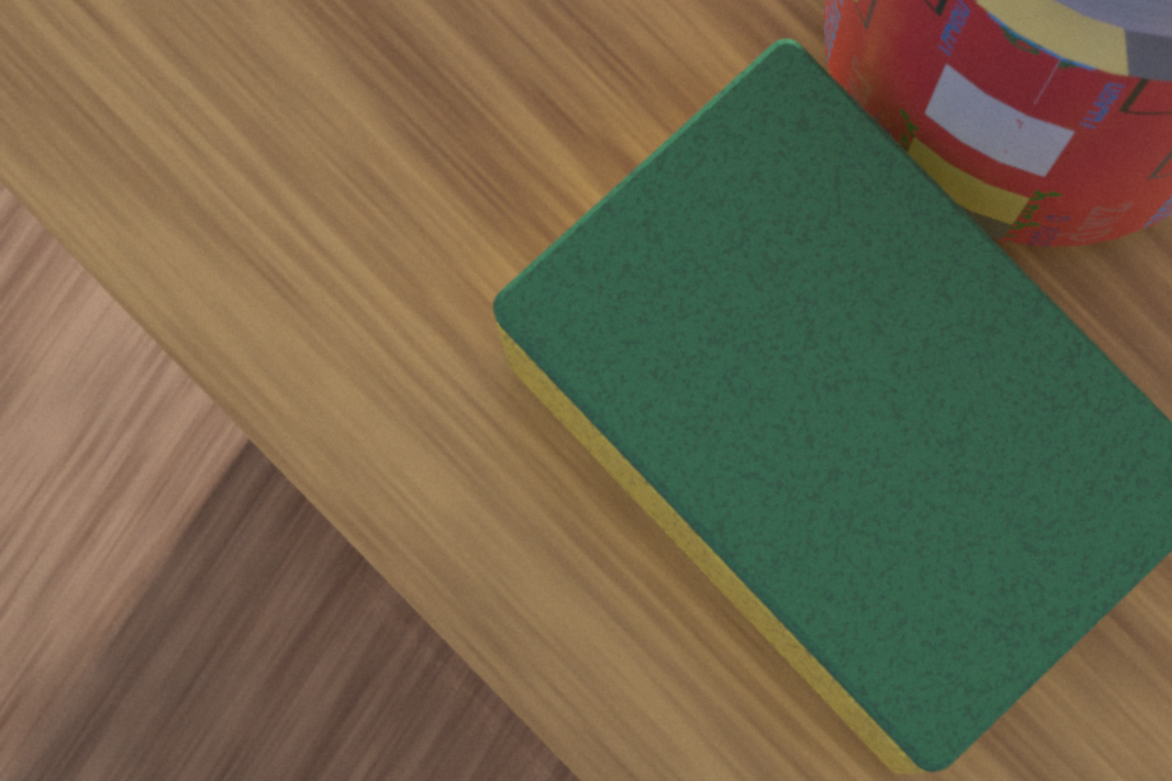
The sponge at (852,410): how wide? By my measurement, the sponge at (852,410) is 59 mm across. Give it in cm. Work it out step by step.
Physical size = 5.9 cm (as stated)
Answer: 5.9 cm
